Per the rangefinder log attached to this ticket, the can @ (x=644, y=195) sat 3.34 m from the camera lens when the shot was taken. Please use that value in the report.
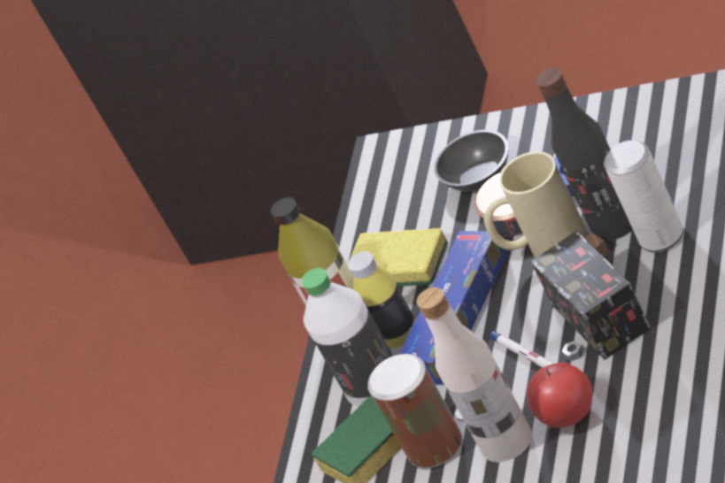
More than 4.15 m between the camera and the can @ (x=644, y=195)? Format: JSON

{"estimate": false}

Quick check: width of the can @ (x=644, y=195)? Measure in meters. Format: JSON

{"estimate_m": 0.05}

